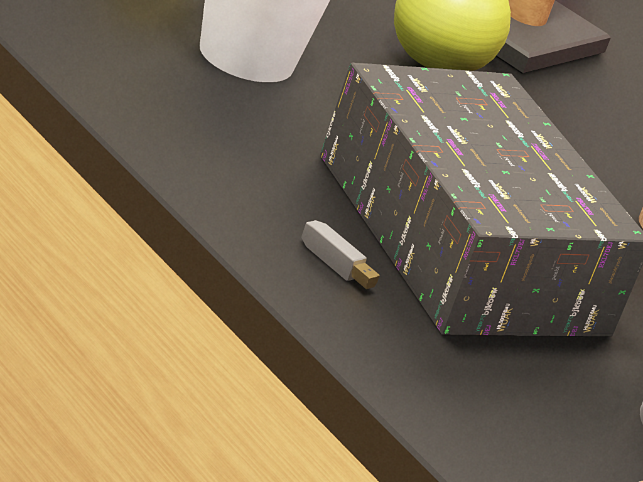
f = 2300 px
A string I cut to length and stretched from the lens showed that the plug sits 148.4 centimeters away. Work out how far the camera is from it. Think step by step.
Depth ≈ 148.4 cm, as given
So the depth is 148.4 cm.
